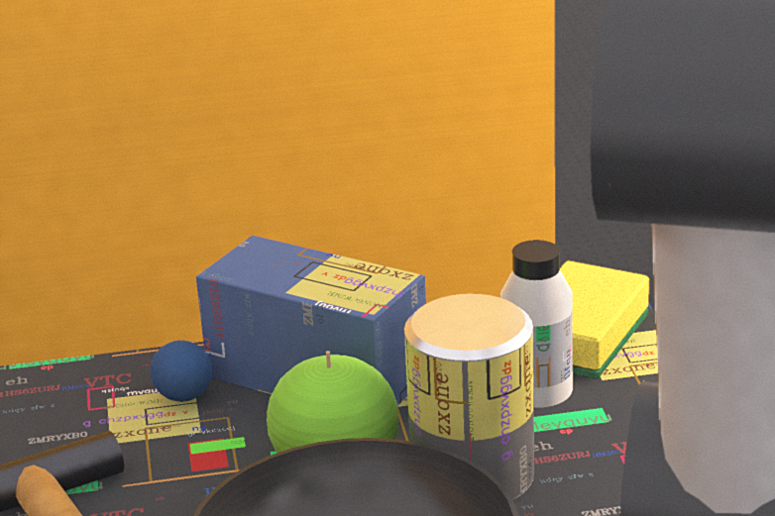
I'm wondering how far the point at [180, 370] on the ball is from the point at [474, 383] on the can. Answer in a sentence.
They're about 232 mm apart.

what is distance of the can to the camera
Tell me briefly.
Approximately 1057 mm.

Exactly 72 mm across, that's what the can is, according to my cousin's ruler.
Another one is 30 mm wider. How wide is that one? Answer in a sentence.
Going by the figure you gave, it's 102 mm.

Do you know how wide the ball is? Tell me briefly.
39 mm

